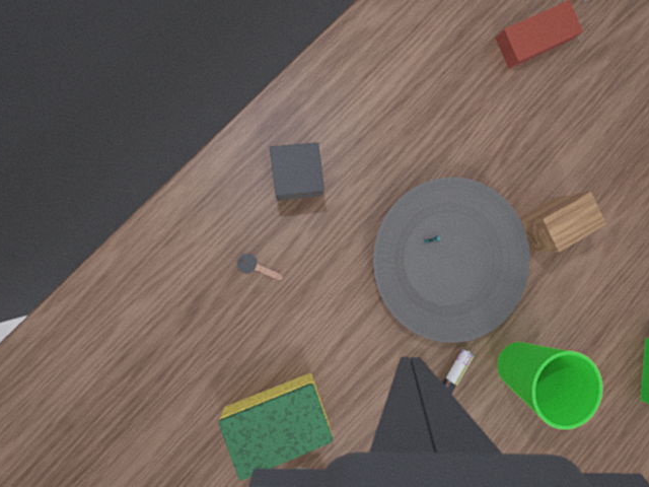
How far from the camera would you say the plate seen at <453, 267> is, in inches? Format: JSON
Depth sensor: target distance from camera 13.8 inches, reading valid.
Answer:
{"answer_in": 13.8}
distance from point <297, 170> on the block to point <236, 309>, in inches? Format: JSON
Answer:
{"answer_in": 4.9}
